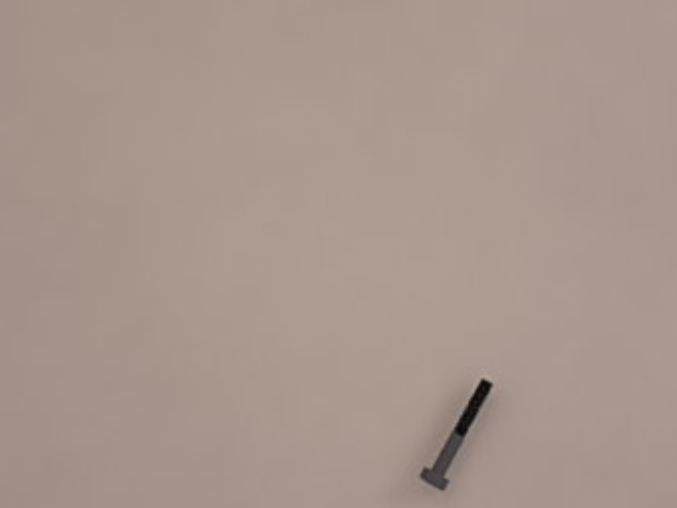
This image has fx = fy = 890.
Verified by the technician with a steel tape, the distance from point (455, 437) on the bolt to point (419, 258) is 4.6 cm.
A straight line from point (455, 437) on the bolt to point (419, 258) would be 4.6 cm long.
